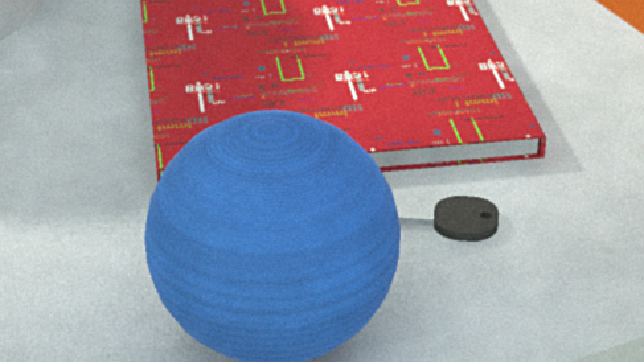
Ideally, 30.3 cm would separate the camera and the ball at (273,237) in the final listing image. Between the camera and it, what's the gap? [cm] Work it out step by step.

Real size: about 7.0 cm
Edges: (182, 327), (362, 148)
Apparent size = sqrt((362 - 182)^2 + (327 - 148)^2) = 254 px
Focal length: about 1370 px
Distance from the camera = focal length * real size / apparent size = 1370 * 7.0 / 254 = 37.8 cm
